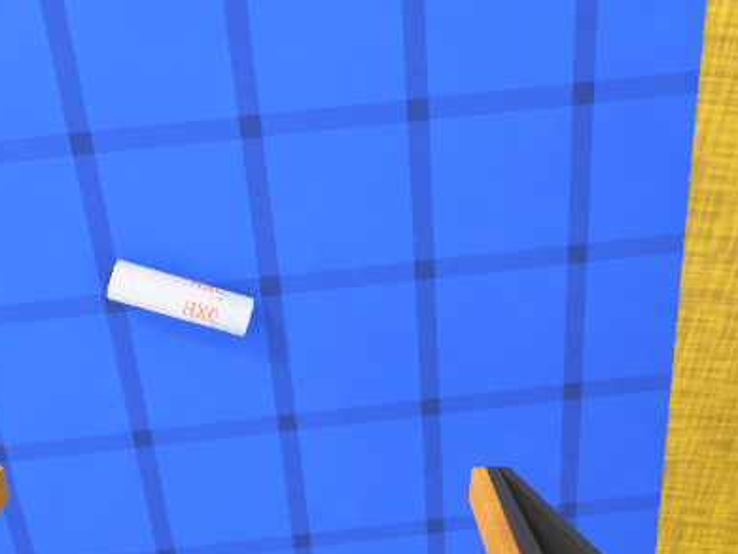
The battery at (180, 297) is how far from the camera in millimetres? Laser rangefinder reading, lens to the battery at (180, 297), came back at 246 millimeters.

246 millimeters

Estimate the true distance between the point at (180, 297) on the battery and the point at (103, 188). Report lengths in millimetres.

47 millimeters

